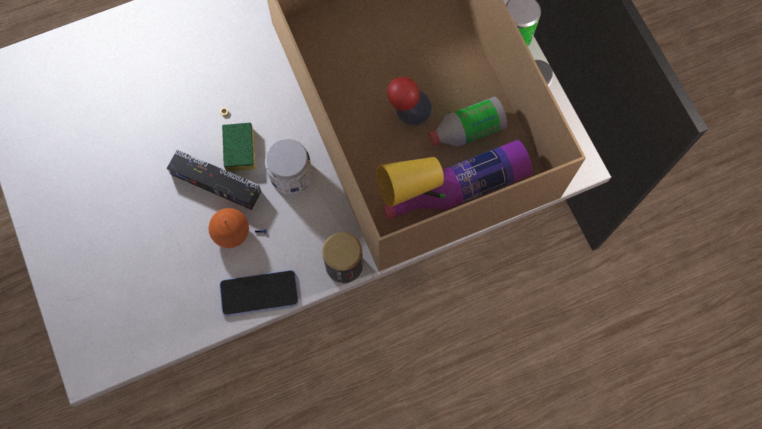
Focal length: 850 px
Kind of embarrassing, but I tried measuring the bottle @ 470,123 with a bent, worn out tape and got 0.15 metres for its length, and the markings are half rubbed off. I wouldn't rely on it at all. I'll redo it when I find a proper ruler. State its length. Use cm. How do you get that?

Distance from the camera ≈ 171.5 cm
Edge pixels: (429, 139), (503, 110)
Span in pixels = √((503 − 429)² + (139 − 110)²) = 79 px
True span = distance from the camera × span in pixels ÷ focal length = 171.5 × 79 ÷ 850 = 15.9 cm
